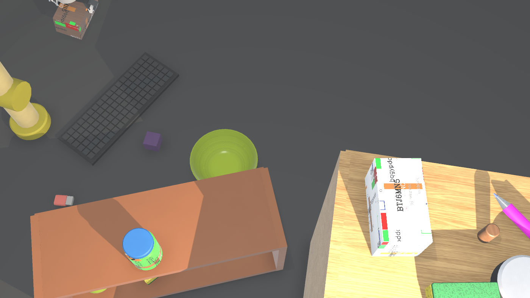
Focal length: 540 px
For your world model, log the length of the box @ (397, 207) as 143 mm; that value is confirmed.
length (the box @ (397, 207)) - 143 mm
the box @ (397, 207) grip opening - 91 mm
